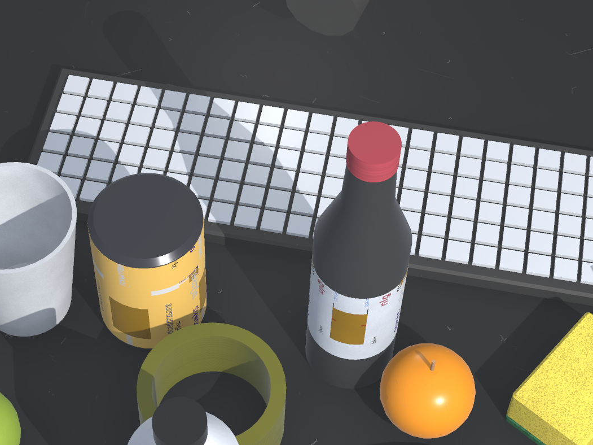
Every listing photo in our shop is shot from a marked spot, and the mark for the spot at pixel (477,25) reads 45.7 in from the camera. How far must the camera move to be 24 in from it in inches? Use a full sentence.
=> That comes to 21.7 in.
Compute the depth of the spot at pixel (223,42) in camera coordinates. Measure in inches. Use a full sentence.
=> Measured from the camera, the spot at pixel (223,42) is 45 in away.
